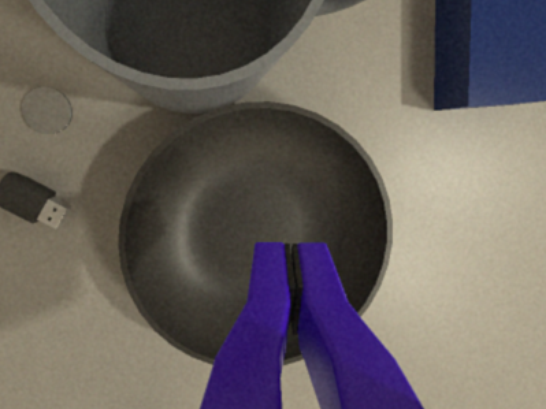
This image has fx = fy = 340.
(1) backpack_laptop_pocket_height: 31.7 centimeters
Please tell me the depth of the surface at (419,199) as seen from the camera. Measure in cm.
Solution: ~21.7 centimeters
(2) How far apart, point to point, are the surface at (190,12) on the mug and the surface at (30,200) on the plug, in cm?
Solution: ~12.2 centimeters
